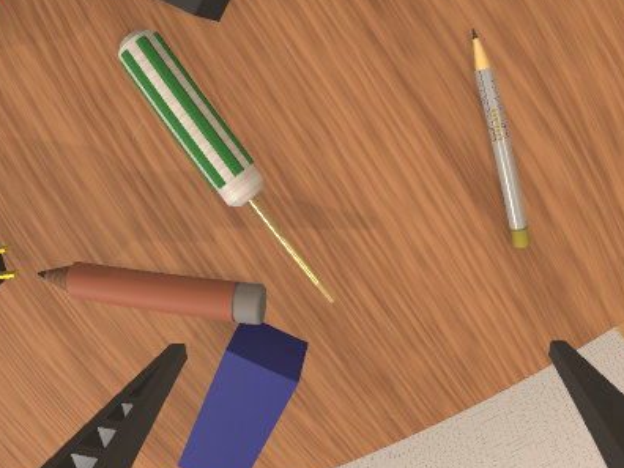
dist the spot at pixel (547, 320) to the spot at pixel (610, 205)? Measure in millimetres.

57

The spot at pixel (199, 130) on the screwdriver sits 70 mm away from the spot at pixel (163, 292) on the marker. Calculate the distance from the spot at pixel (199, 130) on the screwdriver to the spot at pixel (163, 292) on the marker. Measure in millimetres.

70

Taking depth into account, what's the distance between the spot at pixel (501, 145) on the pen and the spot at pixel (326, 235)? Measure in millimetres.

78

